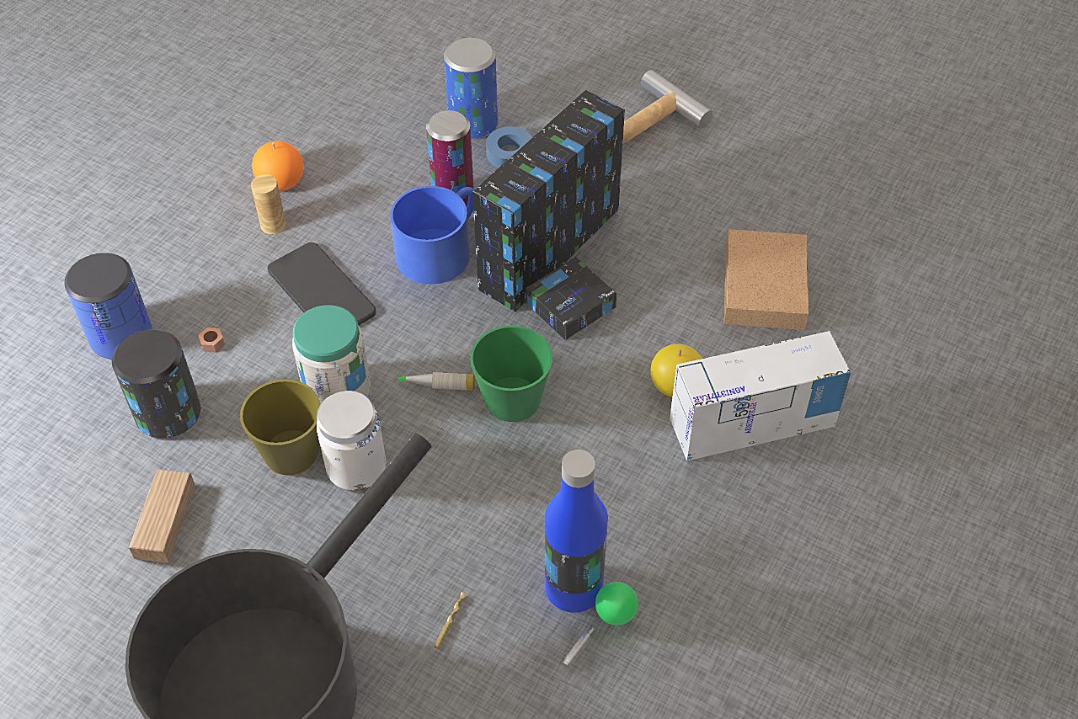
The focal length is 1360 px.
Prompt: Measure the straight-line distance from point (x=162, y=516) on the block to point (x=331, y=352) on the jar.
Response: 0.25 metres

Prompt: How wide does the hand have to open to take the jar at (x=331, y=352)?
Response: 0.07 metres

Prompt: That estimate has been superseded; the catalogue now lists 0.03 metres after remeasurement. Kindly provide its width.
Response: 0.03 metres

